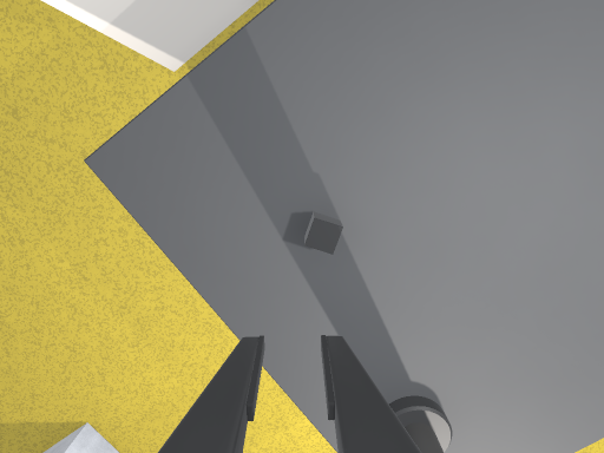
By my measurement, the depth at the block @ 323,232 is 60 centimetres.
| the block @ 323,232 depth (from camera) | 60 centimetres |
